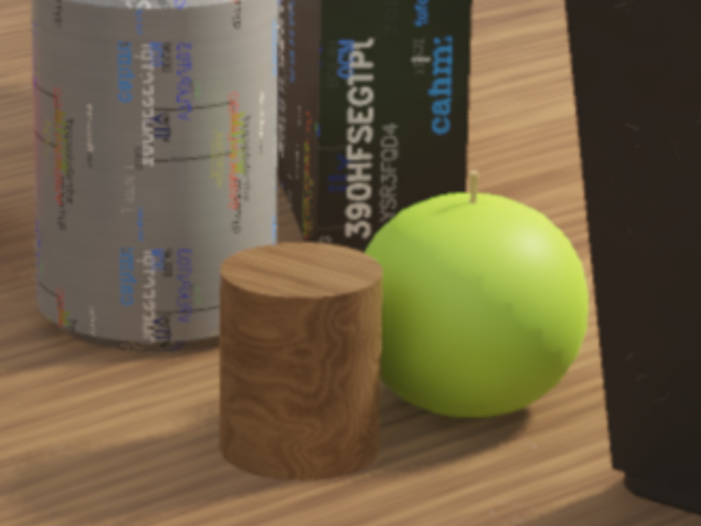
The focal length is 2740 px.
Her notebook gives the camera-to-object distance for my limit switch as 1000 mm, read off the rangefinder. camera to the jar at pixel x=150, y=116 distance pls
906 mm.
